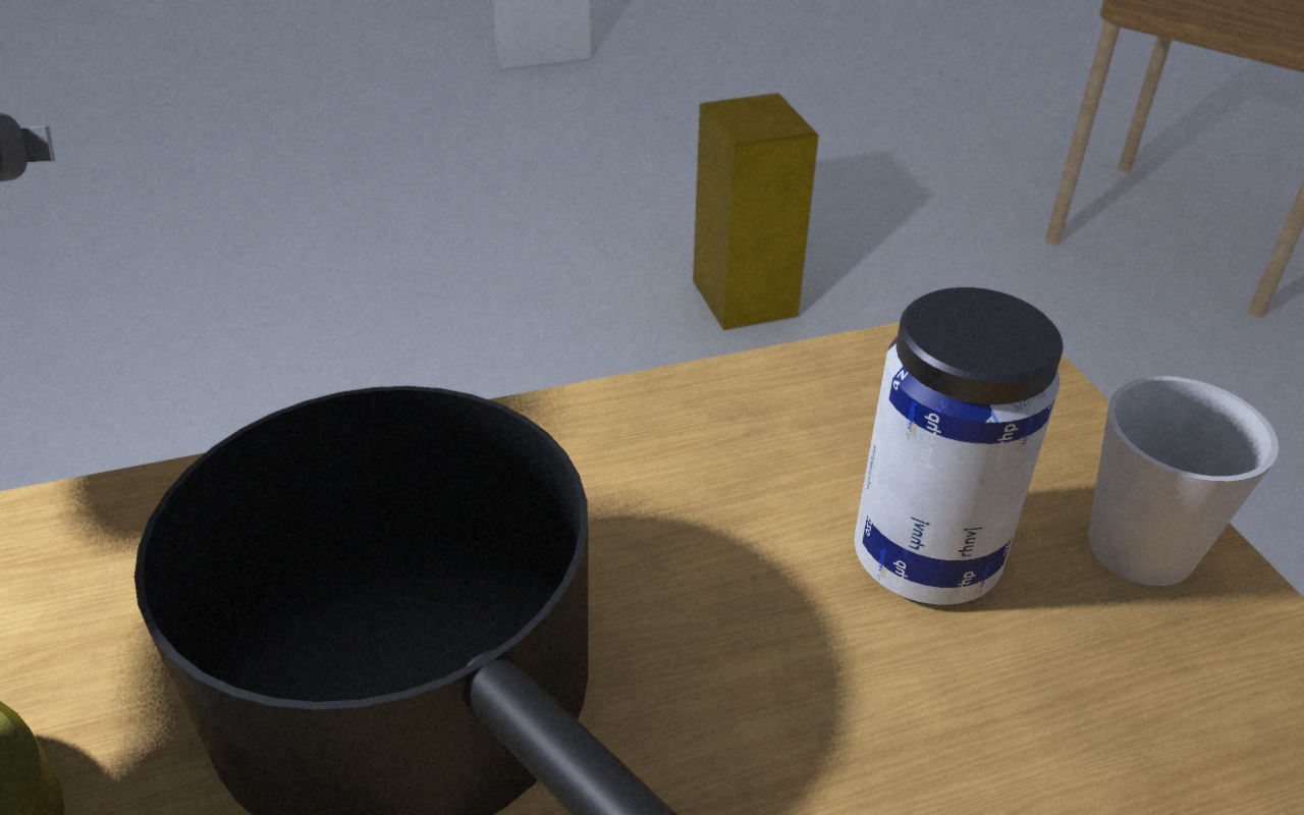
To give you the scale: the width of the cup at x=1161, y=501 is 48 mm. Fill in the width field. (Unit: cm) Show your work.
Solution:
Actual size = 4.8 cm (as stated)
Answer: 4.8 cm
